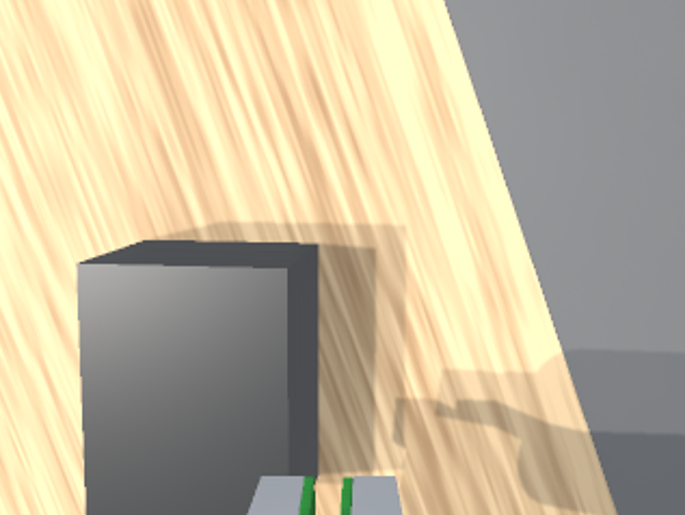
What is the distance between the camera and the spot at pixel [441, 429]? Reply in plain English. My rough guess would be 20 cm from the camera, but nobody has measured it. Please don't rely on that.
Looks like 23.3 cm.

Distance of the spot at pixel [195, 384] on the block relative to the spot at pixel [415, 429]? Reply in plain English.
Roughly 7.1 cm.

